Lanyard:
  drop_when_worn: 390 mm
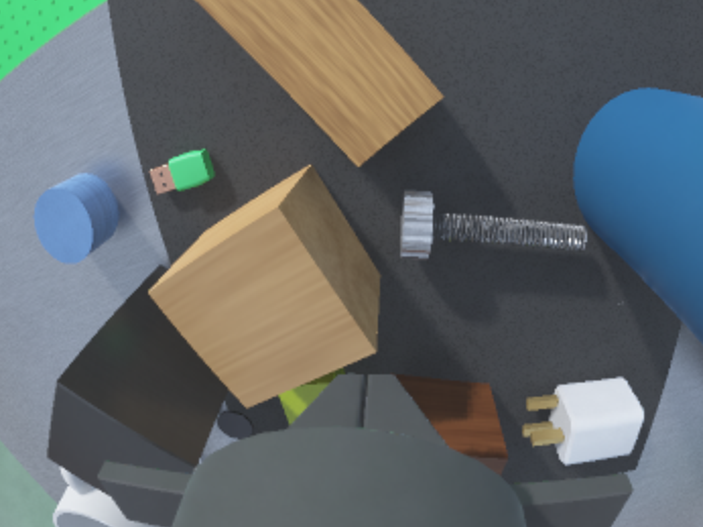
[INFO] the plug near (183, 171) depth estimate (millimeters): 190
